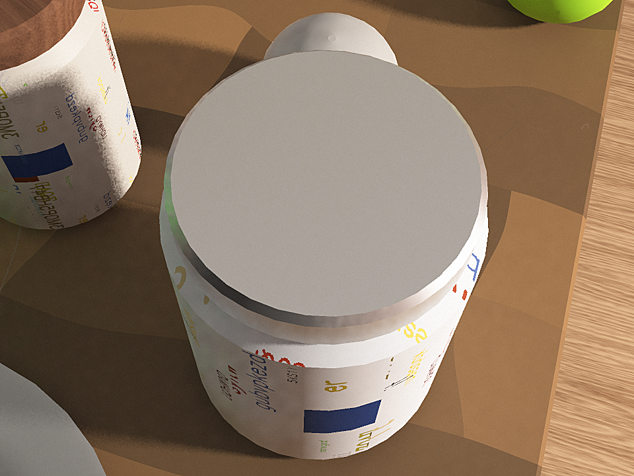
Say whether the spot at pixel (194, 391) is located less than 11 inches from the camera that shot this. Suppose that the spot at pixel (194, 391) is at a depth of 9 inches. yes
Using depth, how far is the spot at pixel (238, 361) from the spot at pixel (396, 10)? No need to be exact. 7 inches
